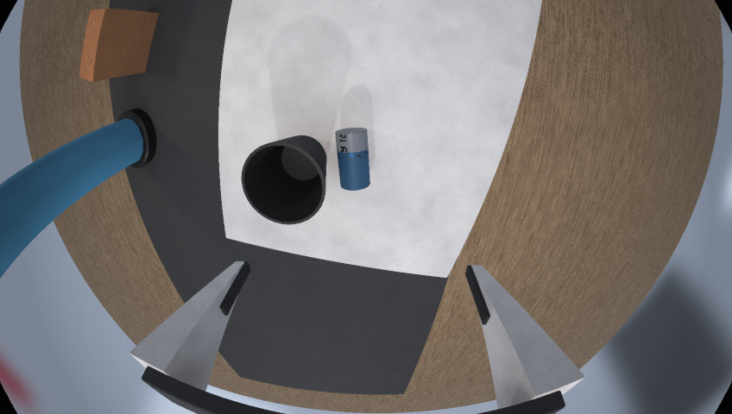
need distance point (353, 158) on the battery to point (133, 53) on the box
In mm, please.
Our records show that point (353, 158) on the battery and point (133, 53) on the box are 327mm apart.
327 mm
